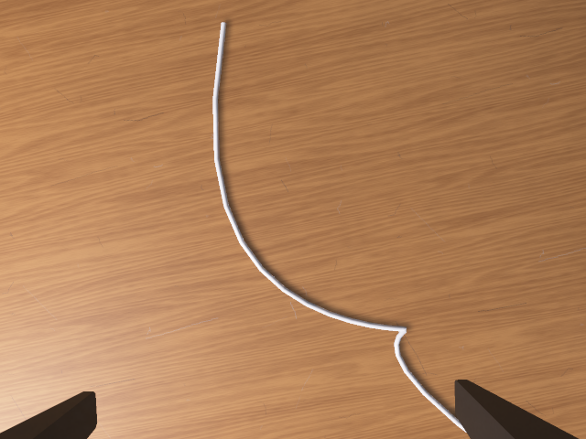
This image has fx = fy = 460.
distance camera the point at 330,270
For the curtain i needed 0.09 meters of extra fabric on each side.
0.366 meters

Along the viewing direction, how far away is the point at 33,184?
0.371 meters

